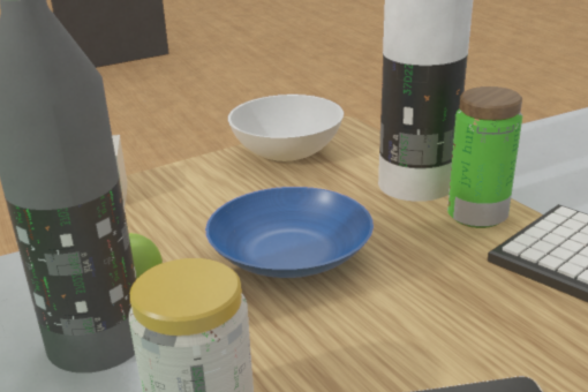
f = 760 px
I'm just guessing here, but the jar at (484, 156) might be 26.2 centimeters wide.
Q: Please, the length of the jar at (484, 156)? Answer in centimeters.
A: 14.2cm end to end.
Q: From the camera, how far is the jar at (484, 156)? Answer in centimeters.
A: Maybe 74.6cm.
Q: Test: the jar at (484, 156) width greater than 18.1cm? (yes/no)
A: no
